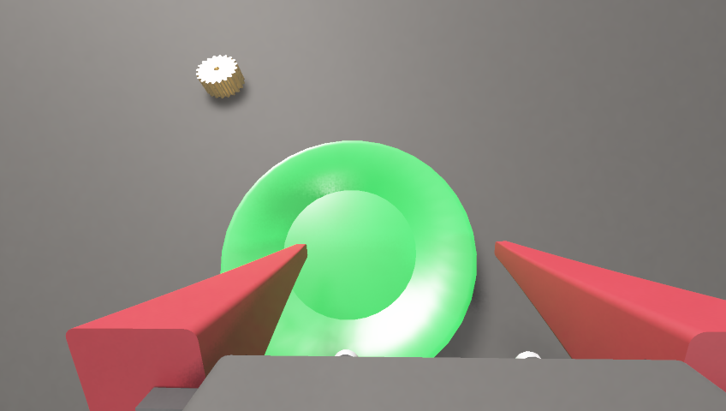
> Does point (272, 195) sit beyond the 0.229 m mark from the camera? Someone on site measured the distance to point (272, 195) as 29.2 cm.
yes
